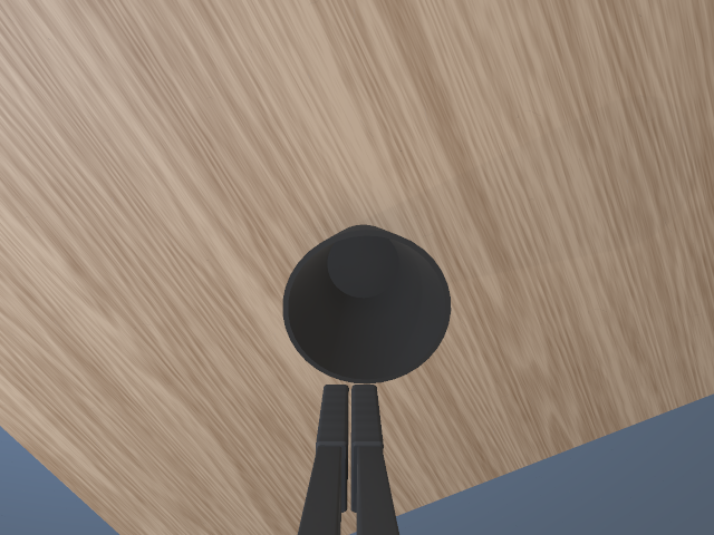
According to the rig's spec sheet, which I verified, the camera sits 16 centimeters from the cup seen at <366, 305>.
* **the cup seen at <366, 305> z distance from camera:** 16 centimeters
